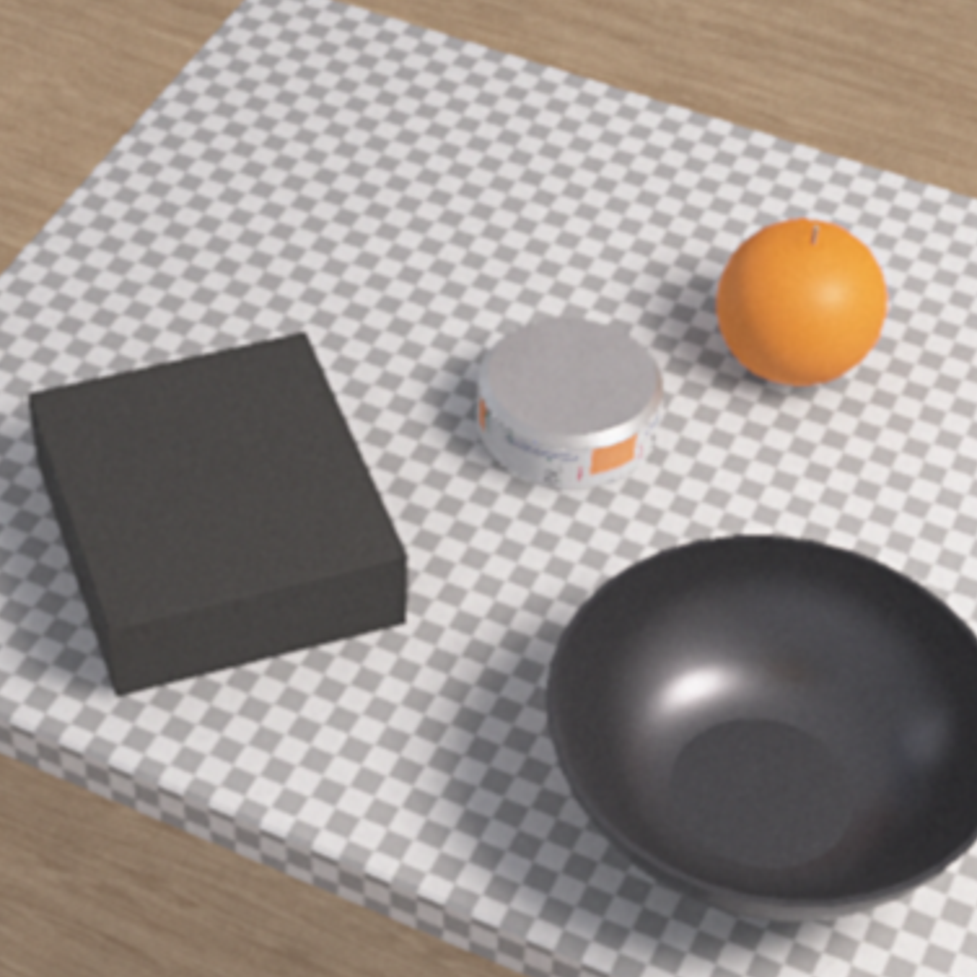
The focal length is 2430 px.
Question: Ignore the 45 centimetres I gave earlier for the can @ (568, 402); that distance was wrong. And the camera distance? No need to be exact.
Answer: 110 centimetres

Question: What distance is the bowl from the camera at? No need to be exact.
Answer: 103 centimetres

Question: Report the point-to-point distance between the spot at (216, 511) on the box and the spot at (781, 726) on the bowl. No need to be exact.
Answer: 26 centimetres

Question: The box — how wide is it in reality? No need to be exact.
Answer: 13 centimetres

